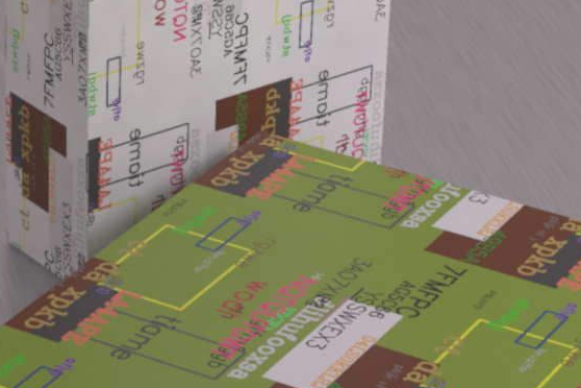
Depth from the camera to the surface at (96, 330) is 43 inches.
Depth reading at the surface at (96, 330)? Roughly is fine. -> 43 inches.
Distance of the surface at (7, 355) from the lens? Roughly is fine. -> Approx. 42 inches.
